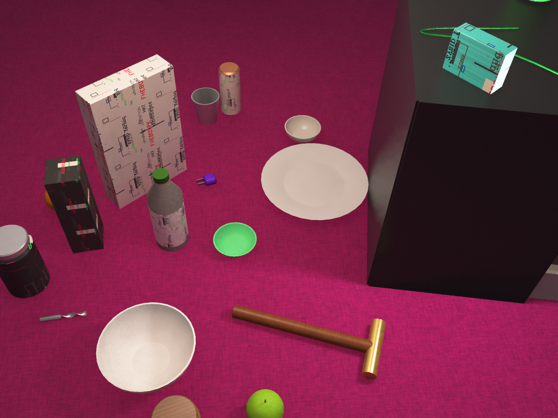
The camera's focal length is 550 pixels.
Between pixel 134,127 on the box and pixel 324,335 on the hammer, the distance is 0.557 metres.
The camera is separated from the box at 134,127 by 1.111 metres.
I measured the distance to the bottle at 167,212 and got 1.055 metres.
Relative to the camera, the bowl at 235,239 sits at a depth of 1.168 metres.
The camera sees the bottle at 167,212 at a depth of 1.055 metres.
